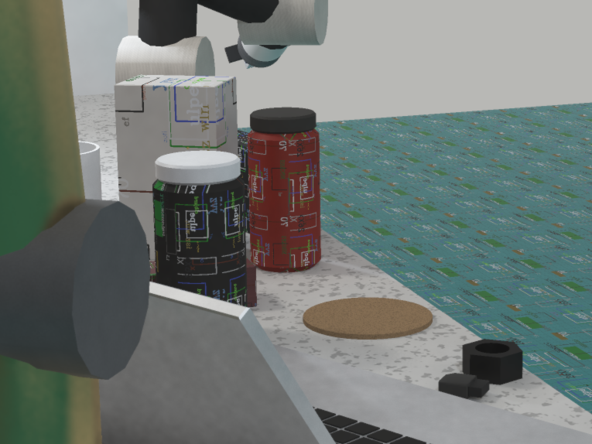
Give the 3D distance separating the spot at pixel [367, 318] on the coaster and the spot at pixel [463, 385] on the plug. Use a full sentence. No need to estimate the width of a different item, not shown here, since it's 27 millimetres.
The Euclidean distance from the spot at pixel [367, 318] on the coaster to the spot at pixel [463, 385] on the plug measures 192 millimetres.

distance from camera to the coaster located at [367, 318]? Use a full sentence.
The coaster located at [367, 318] is at a depth of 1264 millimetres.

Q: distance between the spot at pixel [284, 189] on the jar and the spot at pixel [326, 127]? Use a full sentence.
The 3D distance between the spot at pixel [284, 189] on the jar and the spot at pixel [326, 127] comes to 4568 millimetres.

